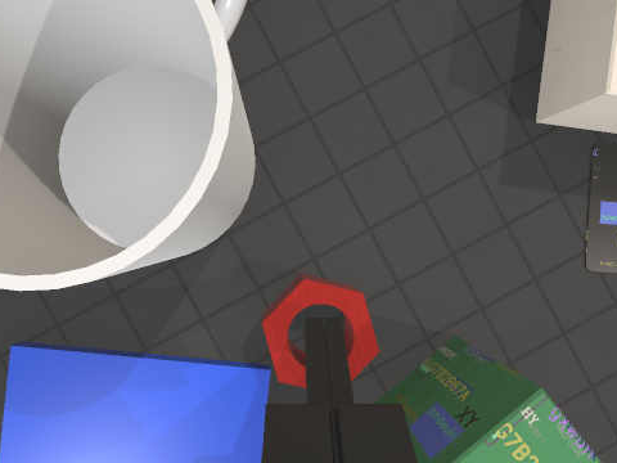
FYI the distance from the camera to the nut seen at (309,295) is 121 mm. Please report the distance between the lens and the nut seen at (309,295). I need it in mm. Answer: 121 mm
